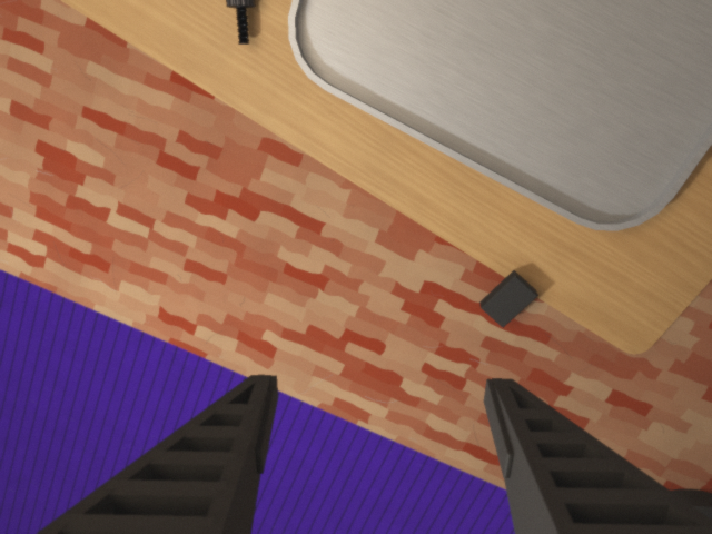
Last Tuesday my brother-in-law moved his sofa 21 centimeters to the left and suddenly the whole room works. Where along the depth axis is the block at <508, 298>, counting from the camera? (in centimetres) 42.2
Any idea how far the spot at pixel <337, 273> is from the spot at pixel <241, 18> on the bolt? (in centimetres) 19.1
